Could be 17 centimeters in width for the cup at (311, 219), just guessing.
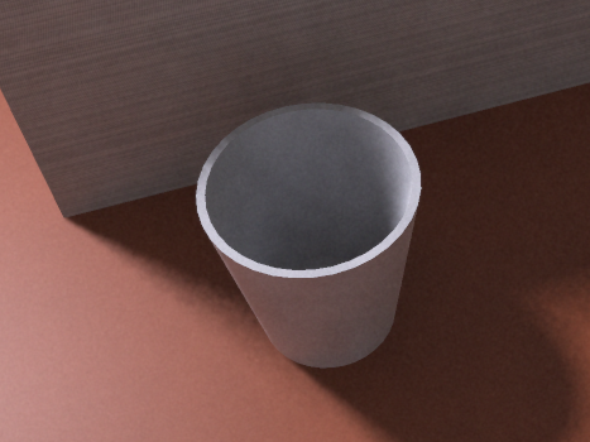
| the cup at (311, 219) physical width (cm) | 7.1 |
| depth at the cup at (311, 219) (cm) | 39.6 |
